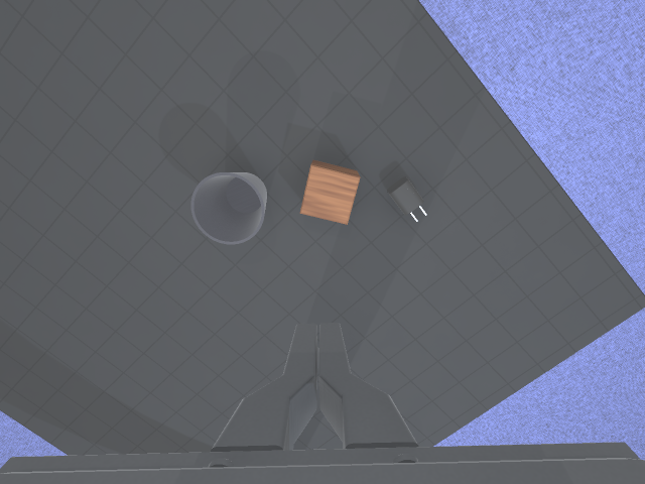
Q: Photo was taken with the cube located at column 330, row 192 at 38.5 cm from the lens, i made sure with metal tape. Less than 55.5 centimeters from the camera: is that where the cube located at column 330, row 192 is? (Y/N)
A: Y
